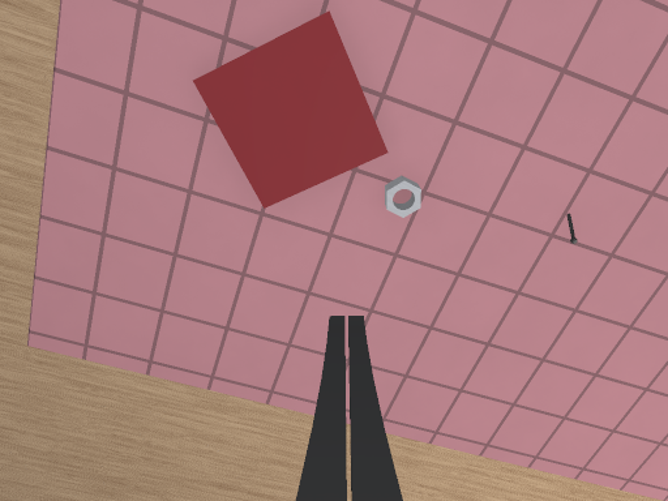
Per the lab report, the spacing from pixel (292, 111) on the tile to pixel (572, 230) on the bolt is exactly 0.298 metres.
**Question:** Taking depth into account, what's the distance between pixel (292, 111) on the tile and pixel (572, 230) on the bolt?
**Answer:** 0.298 metres

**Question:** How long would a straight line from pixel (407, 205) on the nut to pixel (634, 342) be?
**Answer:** It comes to 0.321 metres.

